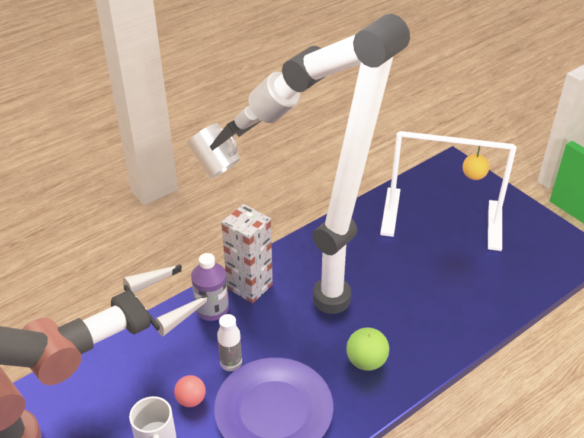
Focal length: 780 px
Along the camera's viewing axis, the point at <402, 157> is 3.11 meters out.
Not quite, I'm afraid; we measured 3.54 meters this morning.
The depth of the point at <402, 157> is 3.54 meters.
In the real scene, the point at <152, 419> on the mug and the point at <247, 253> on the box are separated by 0.41 meters, point to point.
